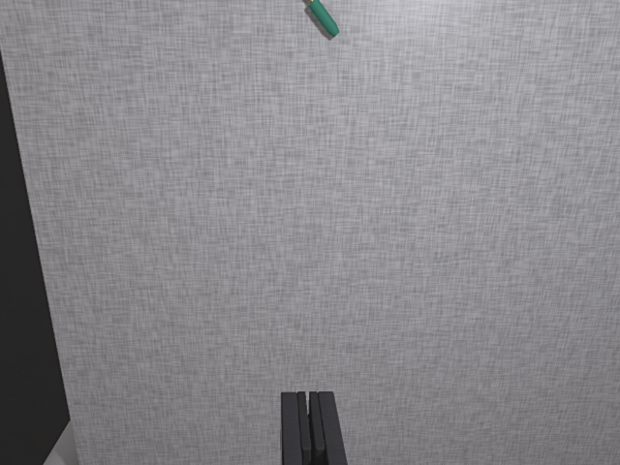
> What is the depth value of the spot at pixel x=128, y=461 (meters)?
0.483
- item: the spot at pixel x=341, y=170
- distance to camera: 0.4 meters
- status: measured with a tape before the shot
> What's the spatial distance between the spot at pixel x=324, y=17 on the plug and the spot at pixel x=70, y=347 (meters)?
0.403
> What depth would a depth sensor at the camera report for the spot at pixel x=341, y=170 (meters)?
0.4
